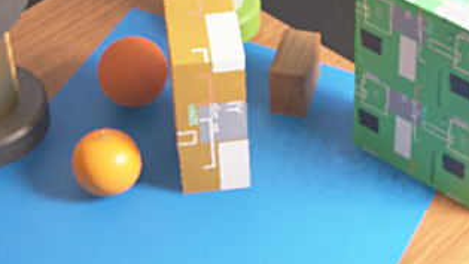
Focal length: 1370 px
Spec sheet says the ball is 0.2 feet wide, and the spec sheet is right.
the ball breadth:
0.2 feet
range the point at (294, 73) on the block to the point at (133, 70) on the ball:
0.5 feet
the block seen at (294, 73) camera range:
3.9 feet
